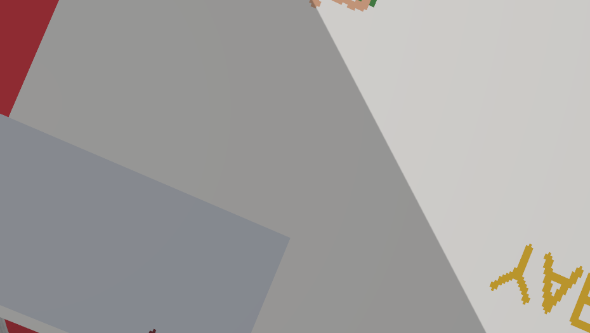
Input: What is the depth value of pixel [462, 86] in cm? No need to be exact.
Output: around 18 centimeters
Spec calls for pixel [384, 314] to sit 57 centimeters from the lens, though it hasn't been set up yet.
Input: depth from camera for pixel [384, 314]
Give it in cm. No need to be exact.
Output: around 17 centimeters
